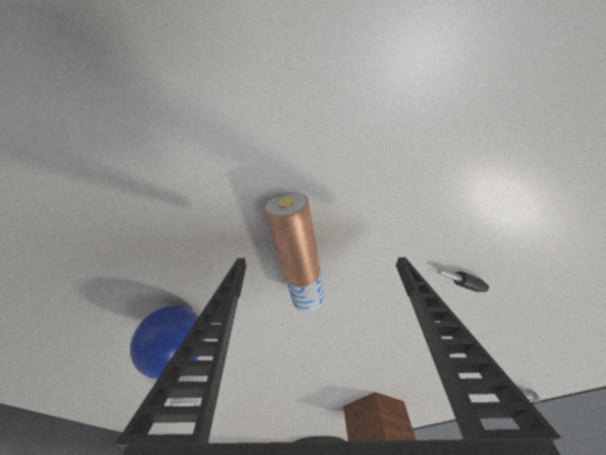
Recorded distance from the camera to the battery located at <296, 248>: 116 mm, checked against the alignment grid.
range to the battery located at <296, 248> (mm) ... 116
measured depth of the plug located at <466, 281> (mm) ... 153
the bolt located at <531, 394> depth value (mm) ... 278
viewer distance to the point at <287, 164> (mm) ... 113
